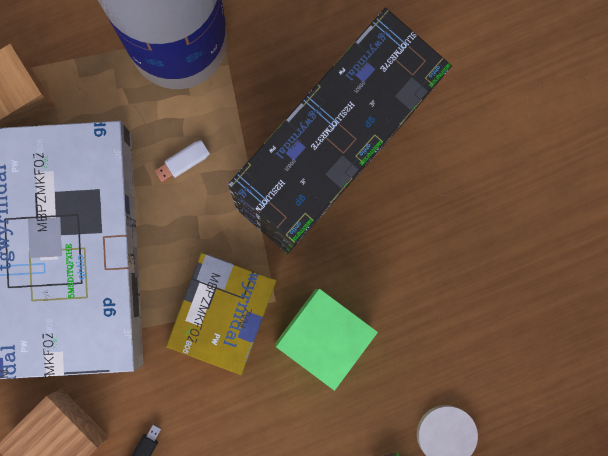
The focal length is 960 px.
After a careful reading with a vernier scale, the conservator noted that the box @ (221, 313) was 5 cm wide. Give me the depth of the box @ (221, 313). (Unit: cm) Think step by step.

True size ≈ 5.0 cm, as given
Opposite edges: (183, 299), (258, 327)
Size in pixels = sqrt((258 - 183)^2 + (327 - 299)^2) = 80 px
Depth = focal length * true size / size in pixels = 960 * 5.0 / 80 = 60.0 cm
